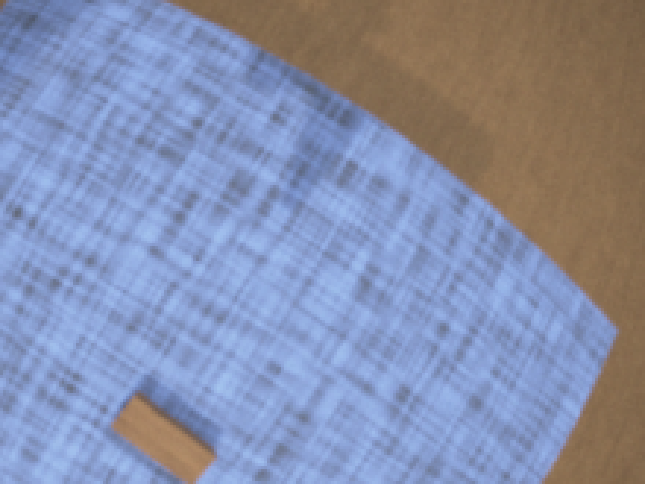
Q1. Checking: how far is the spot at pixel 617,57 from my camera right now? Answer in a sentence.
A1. I'd say 1.503 meters.

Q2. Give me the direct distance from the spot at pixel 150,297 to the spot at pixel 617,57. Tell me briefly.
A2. 1.791 meters

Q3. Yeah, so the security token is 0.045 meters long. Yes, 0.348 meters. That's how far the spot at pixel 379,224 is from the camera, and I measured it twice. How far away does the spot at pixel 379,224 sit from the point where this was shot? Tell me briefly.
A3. 0.348 meters from the camera.

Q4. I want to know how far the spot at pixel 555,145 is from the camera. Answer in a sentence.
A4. The camera is 1.355 meters from the spot at pixel 555,145.

